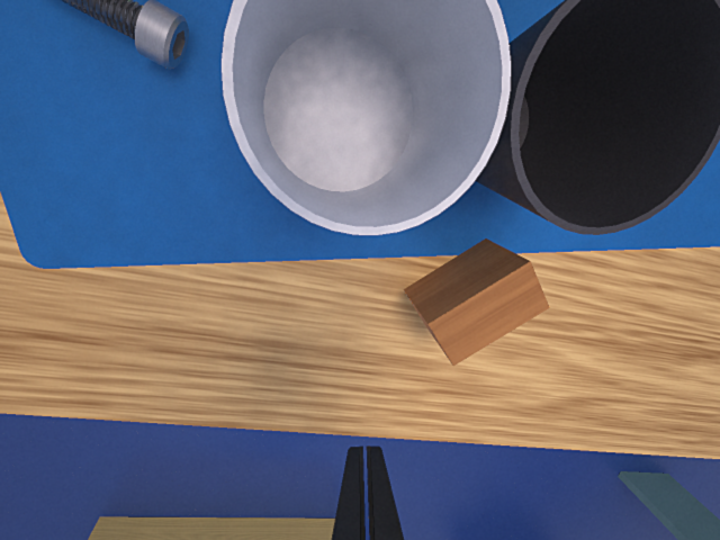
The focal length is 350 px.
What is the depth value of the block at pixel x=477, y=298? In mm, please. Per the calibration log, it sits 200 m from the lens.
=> That 200 m doesn't fit this picture. I'd estimate 200 millimeters.
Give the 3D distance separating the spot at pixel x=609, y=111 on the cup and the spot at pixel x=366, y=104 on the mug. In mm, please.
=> 123 millimeters
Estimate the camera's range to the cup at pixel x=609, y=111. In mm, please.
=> 169 millimeters
